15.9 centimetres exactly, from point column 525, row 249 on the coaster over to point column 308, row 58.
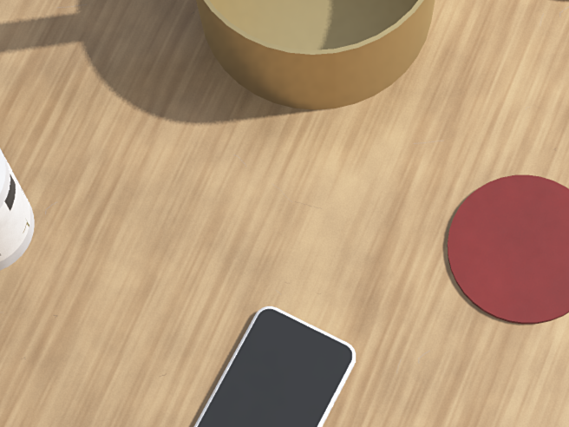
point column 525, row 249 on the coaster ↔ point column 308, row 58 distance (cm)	15.9
